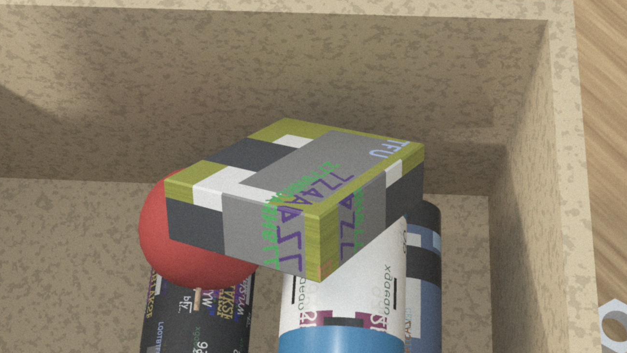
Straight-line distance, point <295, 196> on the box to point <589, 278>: 4.2 inches.
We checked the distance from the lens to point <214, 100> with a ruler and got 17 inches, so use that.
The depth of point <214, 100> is 17 inches.
